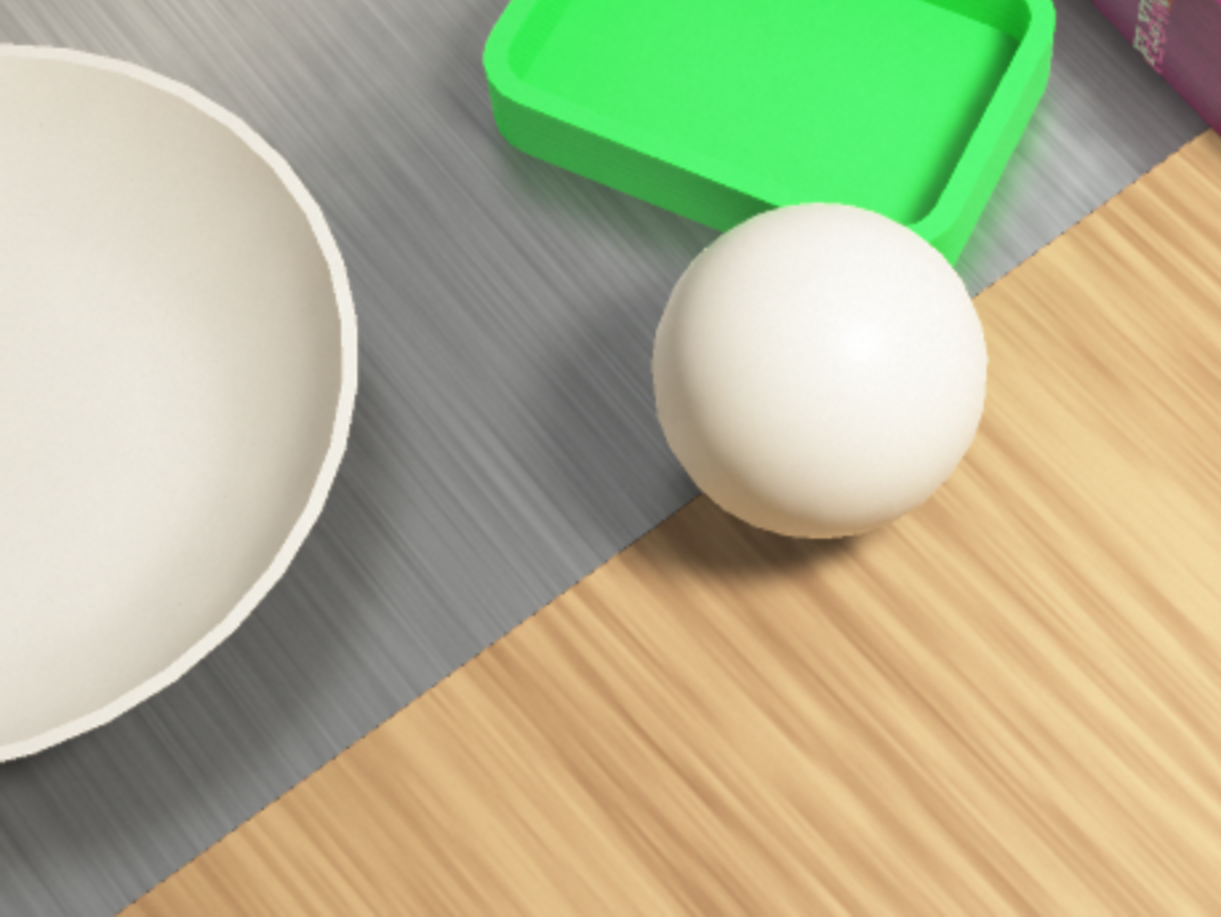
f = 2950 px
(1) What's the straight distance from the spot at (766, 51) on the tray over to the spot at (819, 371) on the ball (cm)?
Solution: 12.9
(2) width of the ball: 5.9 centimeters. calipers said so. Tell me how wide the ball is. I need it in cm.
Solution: 5.9
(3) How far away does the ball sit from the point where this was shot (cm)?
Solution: 50.9
